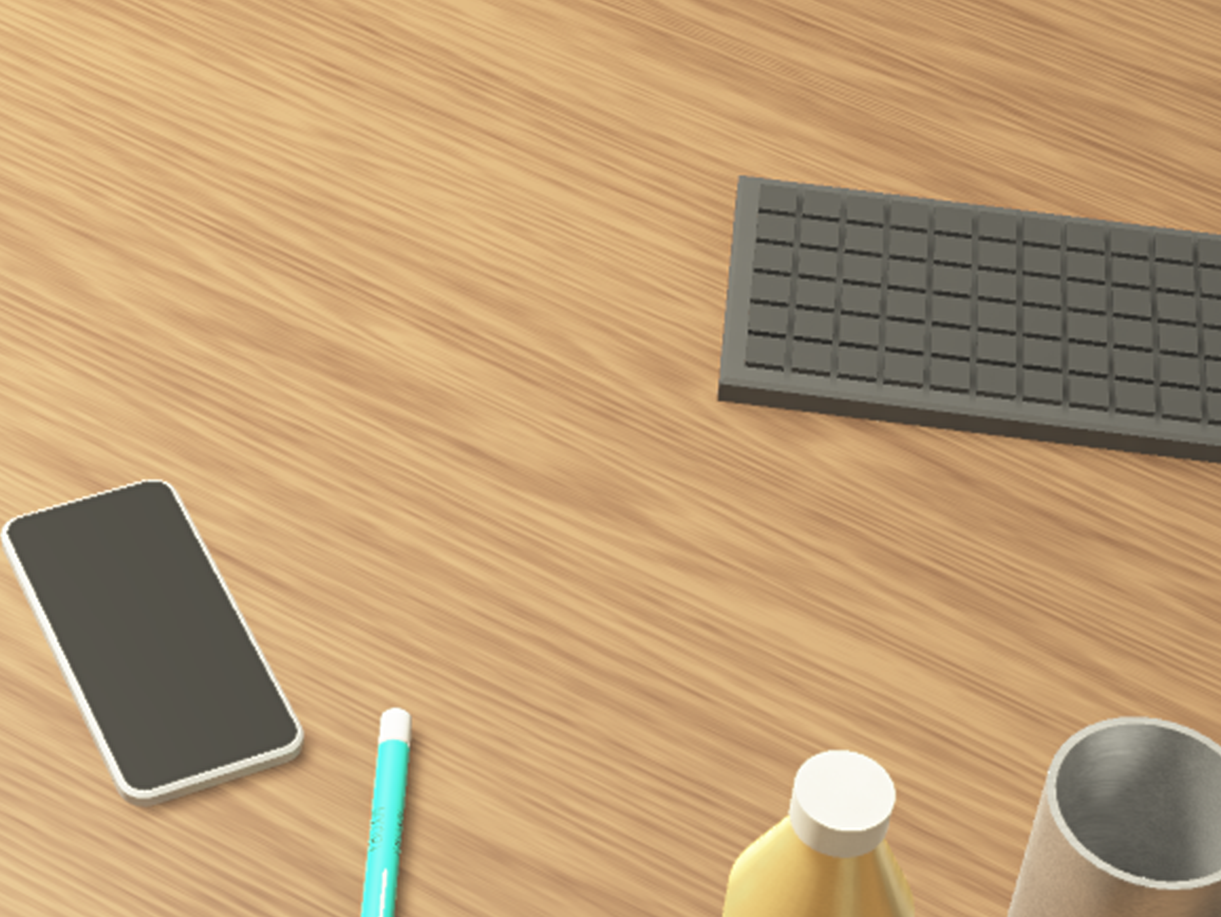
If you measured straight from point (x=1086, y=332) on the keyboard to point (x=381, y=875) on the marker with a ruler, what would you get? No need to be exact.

about 40 centimeters

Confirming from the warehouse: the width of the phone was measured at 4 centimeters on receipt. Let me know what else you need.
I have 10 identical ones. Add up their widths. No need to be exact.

40 centimeters

